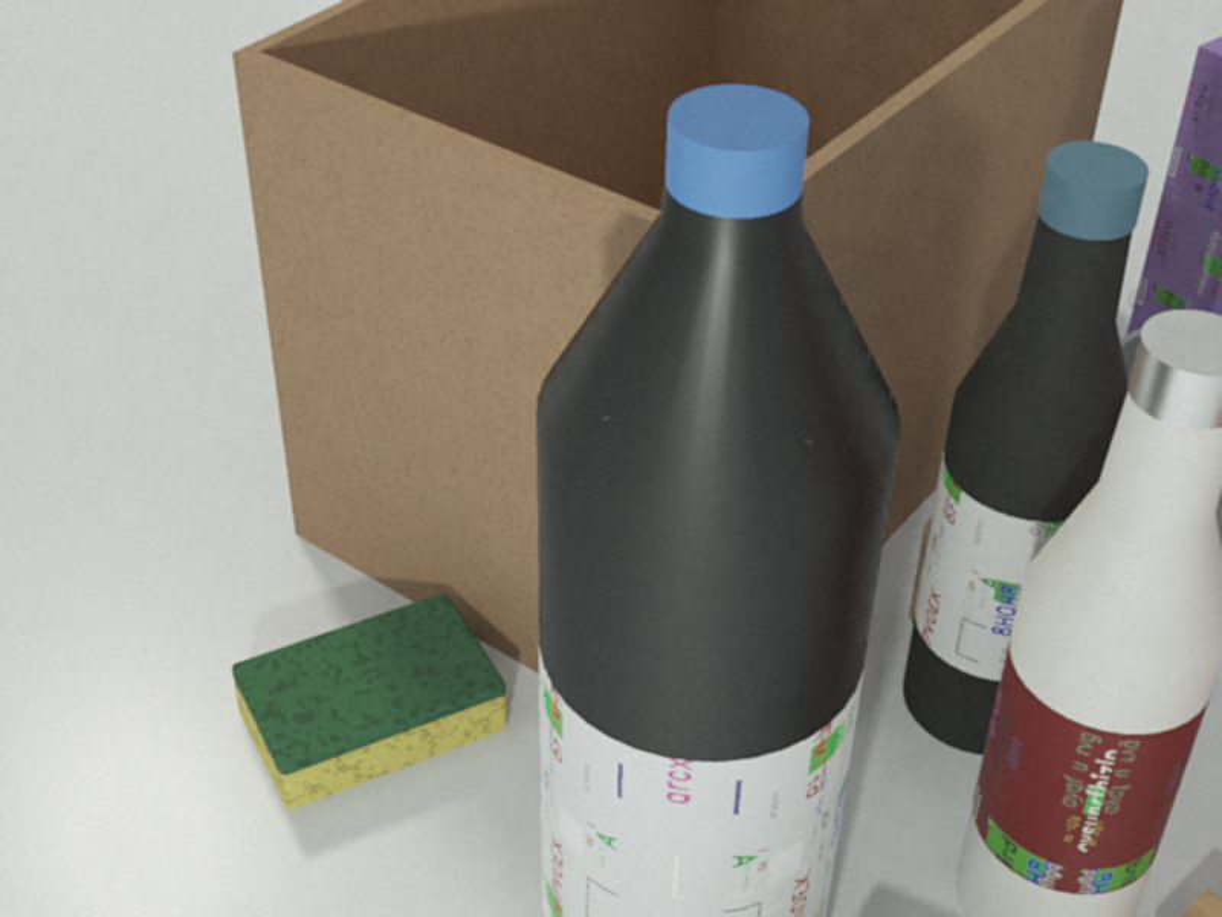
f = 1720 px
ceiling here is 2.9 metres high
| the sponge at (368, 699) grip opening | 0.06 metres |
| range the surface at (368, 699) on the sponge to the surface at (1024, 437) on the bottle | 0.25 metres |
